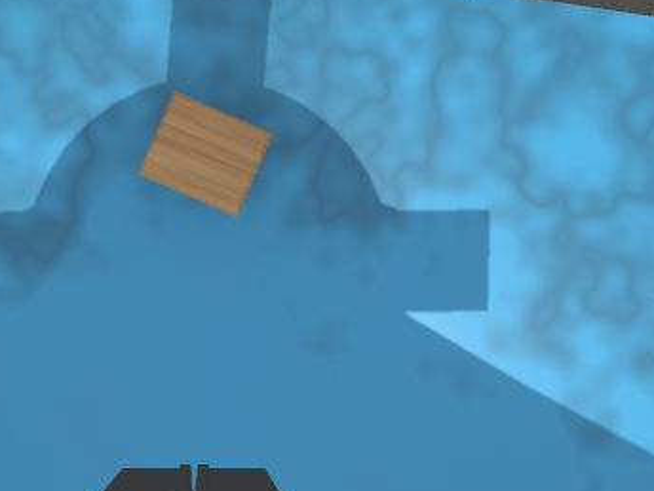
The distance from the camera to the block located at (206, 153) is 21 cm.
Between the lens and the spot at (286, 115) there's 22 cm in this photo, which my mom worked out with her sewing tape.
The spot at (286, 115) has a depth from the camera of 22 cm.
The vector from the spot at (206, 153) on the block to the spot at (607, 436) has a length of 11 cm.
